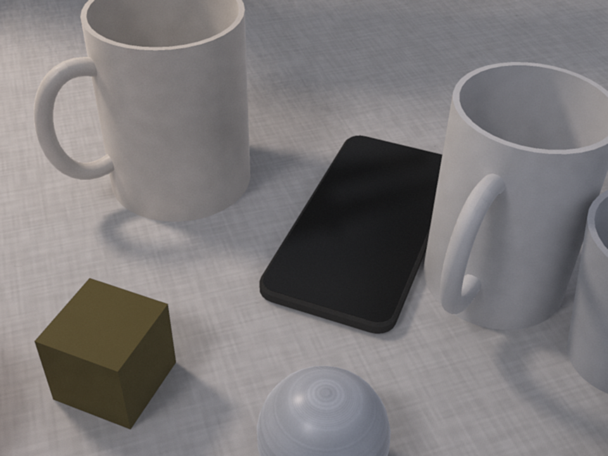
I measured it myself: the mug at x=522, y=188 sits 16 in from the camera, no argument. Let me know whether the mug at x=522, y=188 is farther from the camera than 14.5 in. Yes
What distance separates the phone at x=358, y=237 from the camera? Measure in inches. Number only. 20.6
